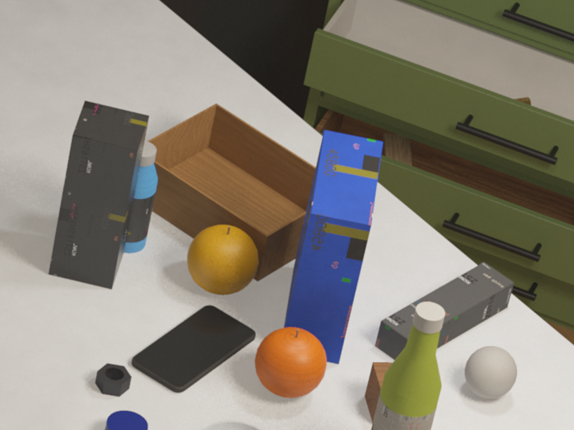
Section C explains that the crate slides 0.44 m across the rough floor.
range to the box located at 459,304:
4.35 m
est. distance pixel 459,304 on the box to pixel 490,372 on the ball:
0.12 m
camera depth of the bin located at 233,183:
4.51 m
